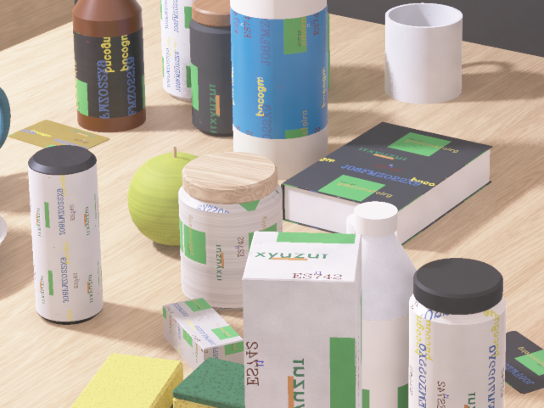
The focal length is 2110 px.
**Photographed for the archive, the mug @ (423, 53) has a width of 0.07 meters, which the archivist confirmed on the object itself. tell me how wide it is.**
0.07 meters wide.

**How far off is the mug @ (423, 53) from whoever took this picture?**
1.95 meters.

